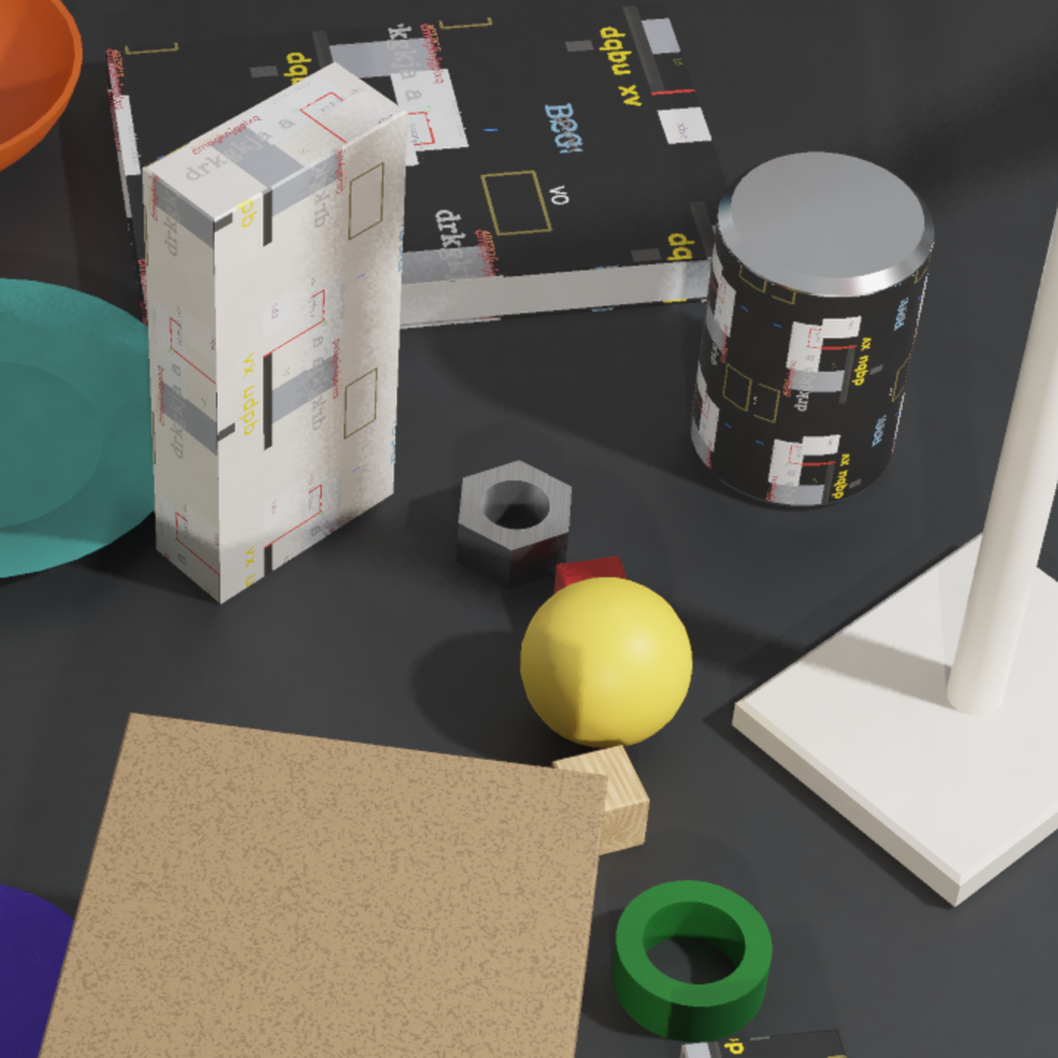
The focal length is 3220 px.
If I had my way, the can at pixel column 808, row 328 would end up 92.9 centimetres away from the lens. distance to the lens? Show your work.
Real size ≈ 12.5 cm
Edge pixels: (788, 504), (835, 154)
Size in pixels = √((835 - 788)² + (504 - 154)²) = 353 px
Distance from the camera = focal length × real size / size in pixels = 3220 × 12.5 / 353 = 114.0 cm
